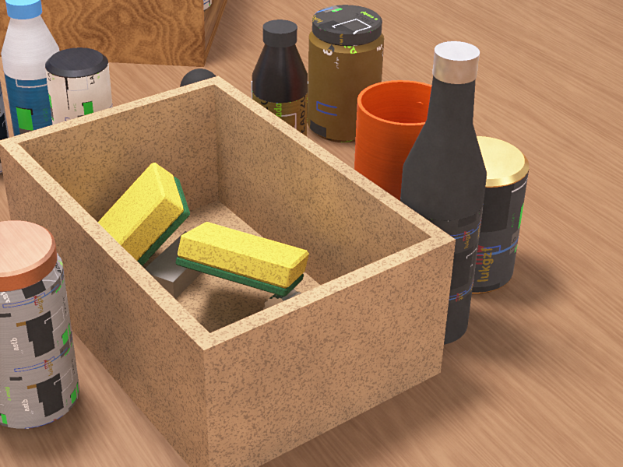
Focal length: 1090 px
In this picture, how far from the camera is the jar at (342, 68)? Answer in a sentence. It's 1.035m away.
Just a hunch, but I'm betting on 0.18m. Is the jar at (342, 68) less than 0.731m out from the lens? no
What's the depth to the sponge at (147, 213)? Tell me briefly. Estimated at 0.84m.
